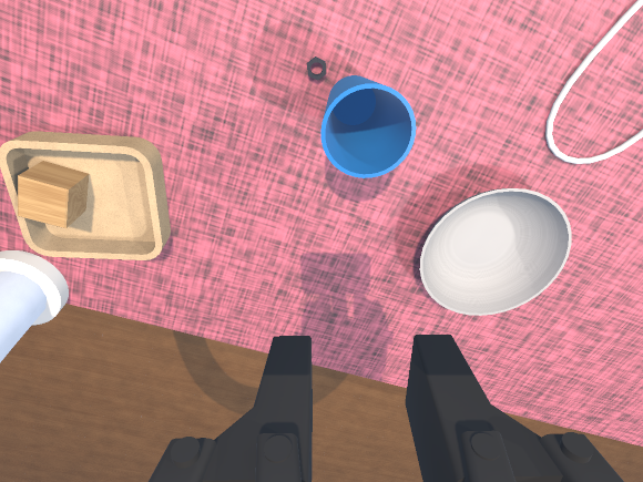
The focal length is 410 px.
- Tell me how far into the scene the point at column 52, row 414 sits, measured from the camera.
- 1500 mm
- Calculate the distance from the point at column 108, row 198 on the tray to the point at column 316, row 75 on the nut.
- 238 mm
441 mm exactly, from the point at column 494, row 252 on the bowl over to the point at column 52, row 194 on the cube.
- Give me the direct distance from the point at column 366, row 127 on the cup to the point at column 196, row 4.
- 171 mm
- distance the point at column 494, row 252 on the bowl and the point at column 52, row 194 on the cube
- 441 mm
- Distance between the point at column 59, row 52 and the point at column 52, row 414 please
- 1602 mm
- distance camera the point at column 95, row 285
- 459 mm
